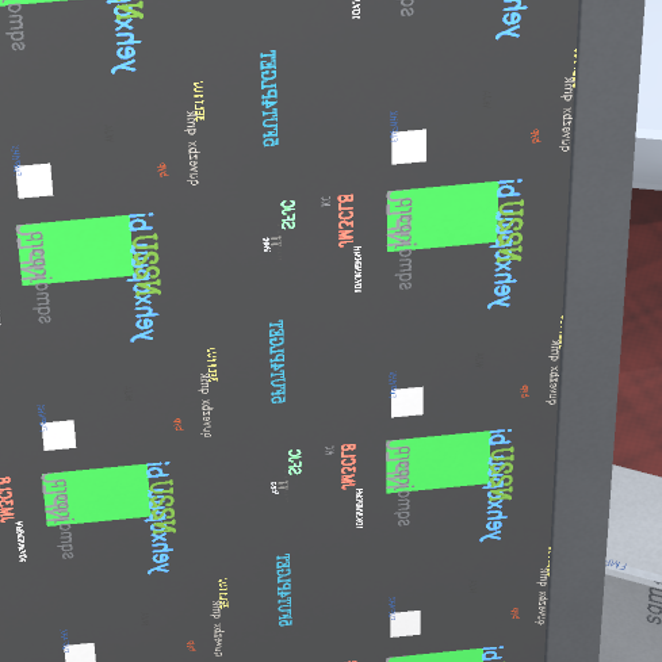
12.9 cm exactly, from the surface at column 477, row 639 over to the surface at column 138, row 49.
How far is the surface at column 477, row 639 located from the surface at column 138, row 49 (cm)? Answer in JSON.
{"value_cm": 12.9}
